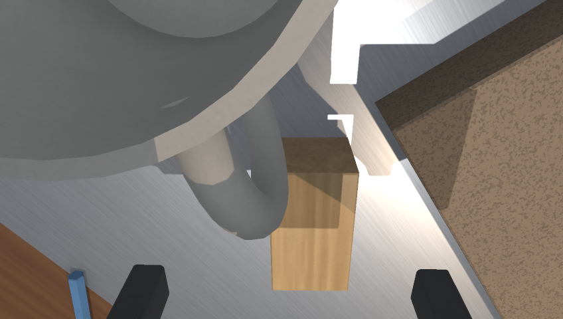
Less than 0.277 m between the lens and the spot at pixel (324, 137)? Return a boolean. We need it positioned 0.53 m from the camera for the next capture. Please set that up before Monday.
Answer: True.
